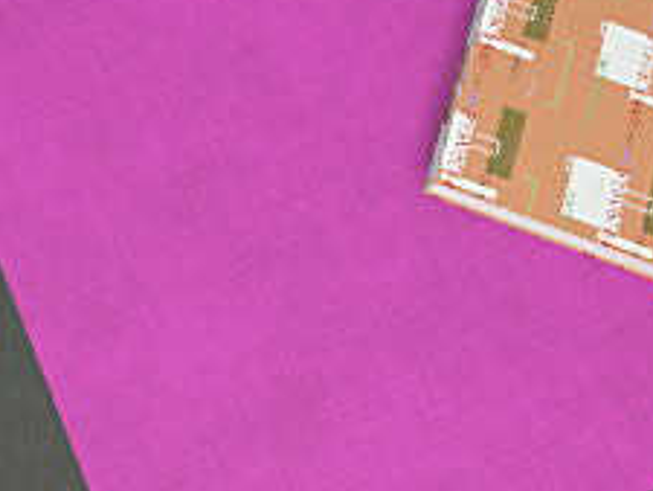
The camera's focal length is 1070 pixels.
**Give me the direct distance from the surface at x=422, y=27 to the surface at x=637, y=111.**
Approximately 0.106 m.

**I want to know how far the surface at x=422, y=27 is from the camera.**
It's roughly 0.546 m from the lens.

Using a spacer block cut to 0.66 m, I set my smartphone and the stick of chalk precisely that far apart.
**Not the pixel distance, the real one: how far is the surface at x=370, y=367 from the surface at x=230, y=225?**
Roughly 0.088 m in a straight line.

